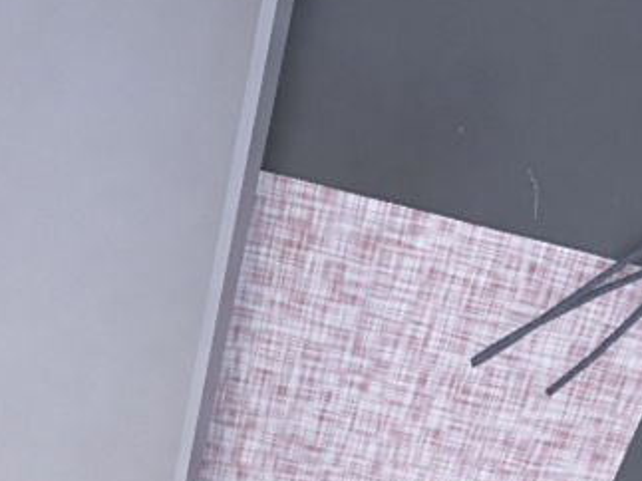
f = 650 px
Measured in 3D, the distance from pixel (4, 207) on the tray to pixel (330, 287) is 12 centimetres.
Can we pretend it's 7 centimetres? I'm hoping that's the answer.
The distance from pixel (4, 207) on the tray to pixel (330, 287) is 12 centimetres.
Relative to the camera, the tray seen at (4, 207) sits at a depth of 26 centimetres.
